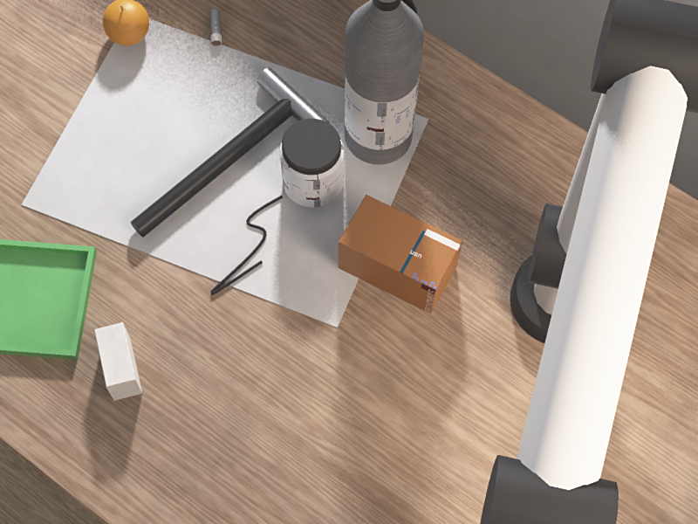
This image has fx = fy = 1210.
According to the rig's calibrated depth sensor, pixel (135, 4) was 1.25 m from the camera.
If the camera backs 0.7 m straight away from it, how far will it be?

1.95 m

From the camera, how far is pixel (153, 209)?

around 1.18 m

